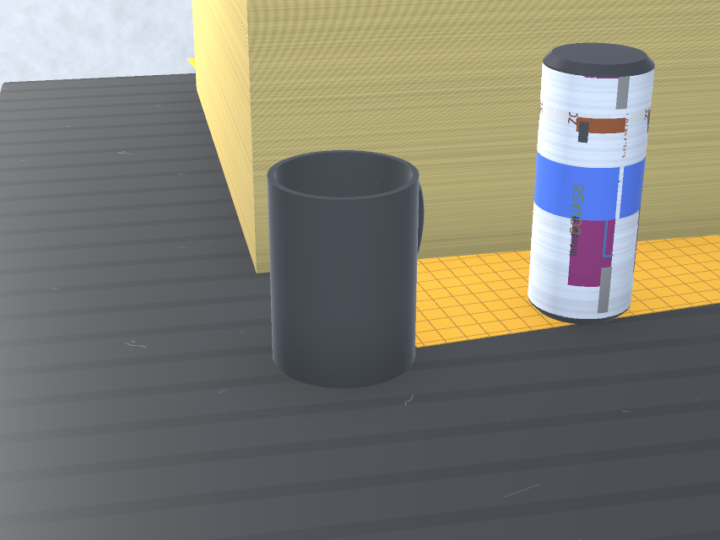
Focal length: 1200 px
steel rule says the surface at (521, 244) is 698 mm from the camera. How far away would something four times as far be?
2792 mm
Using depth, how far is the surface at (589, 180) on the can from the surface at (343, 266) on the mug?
134 mm
